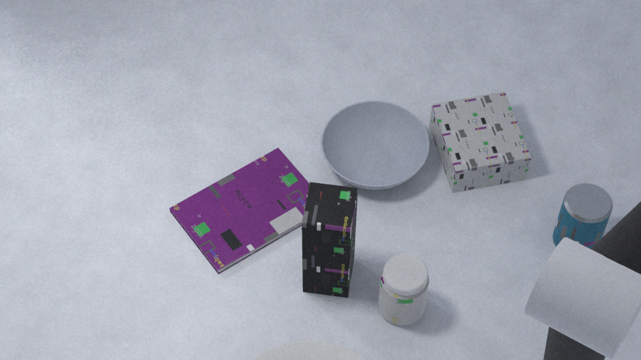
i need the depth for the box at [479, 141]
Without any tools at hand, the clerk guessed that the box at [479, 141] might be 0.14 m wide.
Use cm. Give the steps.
Actual size ≈ 14.0 cm
Edge pixels: (437, 149), (521, 134)
Size in pixels = √((521 − 437)² + (149 − 134)²) = 85 px
Focal length ≈ 1180 px
Depth = focal length × actual size ÷ size in pixels = 1180 × 14.0 ÷ 85 = 194.4 cm
